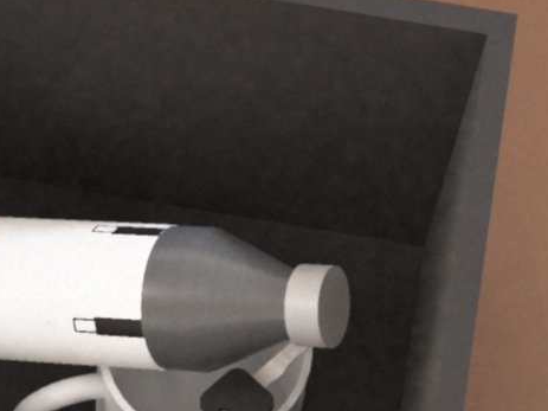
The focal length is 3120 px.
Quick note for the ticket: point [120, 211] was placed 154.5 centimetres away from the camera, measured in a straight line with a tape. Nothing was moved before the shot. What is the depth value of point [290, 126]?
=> 143.4 centimetres
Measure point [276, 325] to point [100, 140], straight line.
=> 20.2 centimetres
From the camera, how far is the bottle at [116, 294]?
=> 132.9 centimetres
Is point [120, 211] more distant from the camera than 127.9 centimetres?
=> yep
